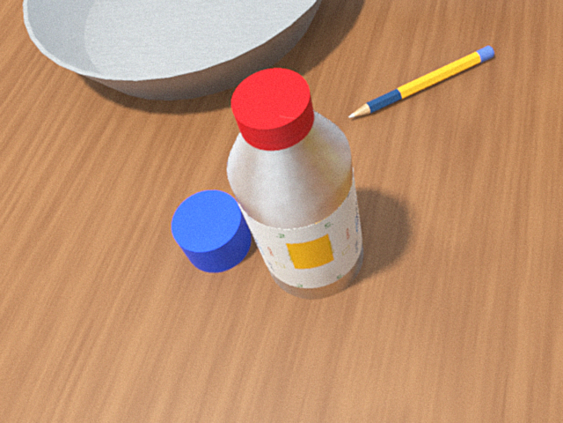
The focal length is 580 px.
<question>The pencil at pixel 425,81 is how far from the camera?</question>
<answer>36.4cm</answer>
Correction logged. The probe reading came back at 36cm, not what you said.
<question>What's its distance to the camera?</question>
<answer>36cm</answer>
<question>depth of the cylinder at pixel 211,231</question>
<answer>30.8cm</answer>
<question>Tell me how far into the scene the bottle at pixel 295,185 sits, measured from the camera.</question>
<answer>22.5cm</answer>
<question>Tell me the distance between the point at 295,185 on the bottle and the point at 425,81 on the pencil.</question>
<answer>17.5cm</answer>
